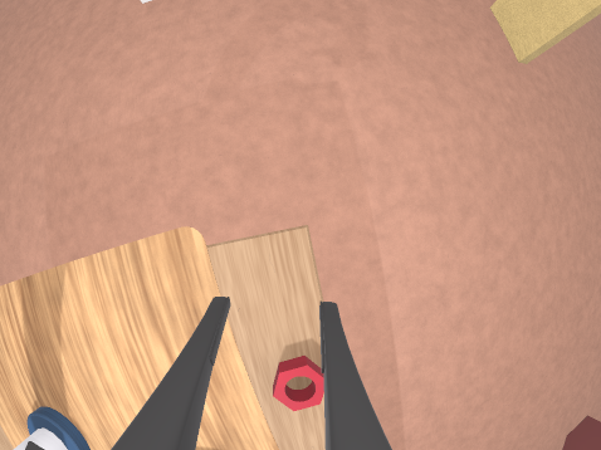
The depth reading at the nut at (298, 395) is 209 millimeters.
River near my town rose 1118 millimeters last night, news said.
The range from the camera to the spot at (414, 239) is 935 millimeters.
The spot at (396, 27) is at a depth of 980 millimeters.
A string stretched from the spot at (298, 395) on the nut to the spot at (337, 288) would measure 708 millimeters.
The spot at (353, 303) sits 907 millimeters from the camera.
